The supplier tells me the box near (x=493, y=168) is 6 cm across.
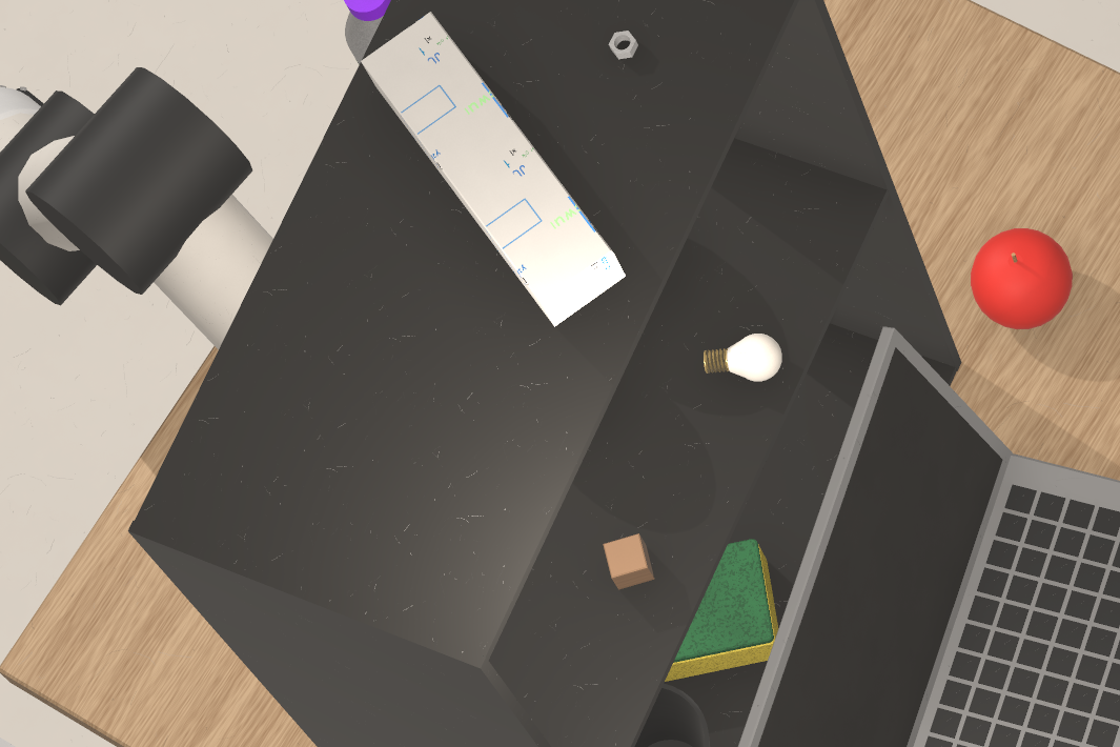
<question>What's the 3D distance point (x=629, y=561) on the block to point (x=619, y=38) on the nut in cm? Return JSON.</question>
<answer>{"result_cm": 43}</answer>
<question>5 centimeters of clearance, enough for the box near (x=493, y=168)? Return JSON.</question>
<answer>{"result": false}</answer>
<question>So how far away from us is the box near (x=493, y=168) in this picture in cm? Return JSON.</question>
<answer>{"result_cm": 330}</answer>
